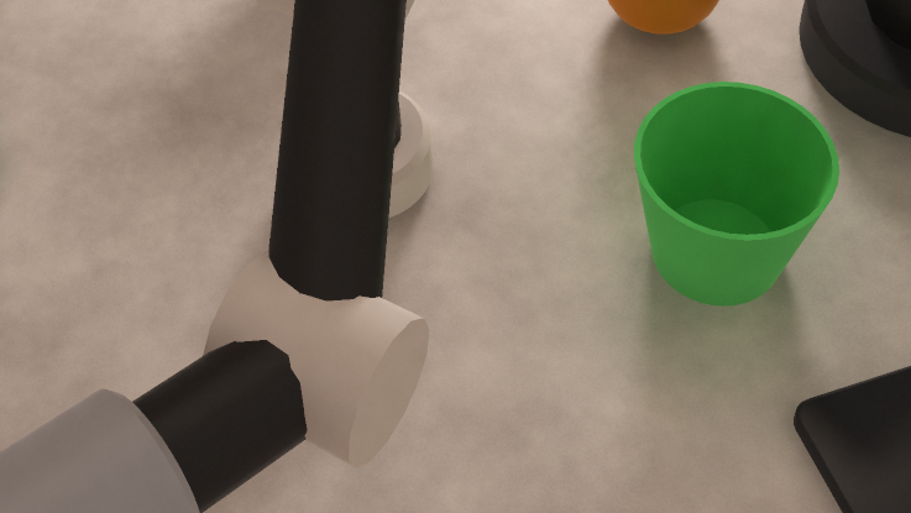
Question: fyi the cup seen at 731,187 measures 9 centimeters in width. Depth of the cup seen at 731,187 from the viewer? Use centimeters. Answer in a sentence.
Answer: The distance between the lens and the cup seen at 731,187 is 68.3 centimeters.

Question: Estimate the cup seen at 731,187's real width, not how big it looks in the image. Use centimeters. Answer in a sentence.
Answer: The width across the cup seen at 731,187 works out to 9 centimeters.

